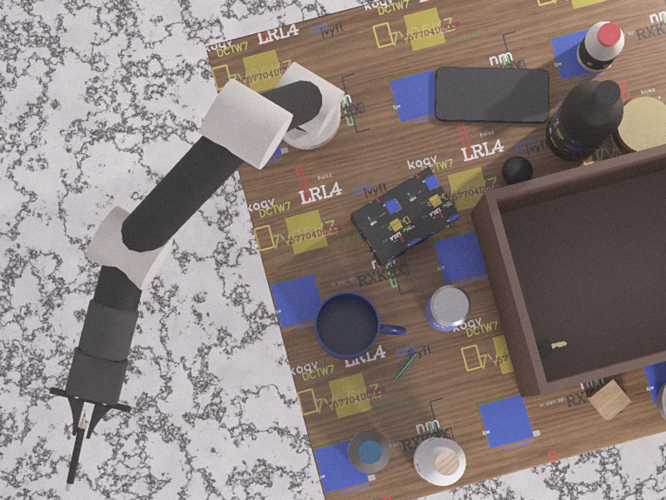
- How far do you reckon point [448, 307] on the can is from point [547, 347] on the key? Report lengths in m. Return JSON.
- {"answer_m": 0.2}
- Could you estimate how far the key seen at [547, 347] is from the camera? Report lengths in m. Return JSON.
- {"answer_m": 2.33}
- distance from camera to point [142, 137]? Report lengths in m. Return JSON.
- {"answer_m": 3.02}
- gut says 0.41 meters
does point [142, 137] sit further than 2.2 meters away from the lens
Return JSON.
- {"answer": true}
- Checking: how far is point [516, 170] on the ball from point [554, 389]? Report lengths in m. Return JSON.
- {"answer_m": 0.35}
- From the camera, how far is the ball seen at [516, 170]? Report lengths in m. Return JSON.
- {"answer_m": 2.32}
